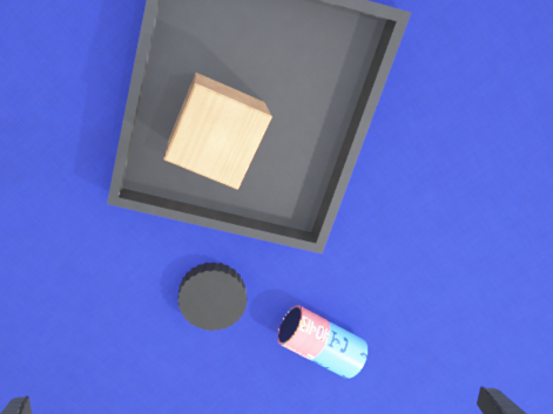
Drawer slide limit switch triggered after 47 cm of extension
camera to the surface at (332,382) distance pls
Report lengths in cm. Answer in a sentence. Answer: In camera coordinates, the surface at (332,382) has a depth of 47.3 cm.
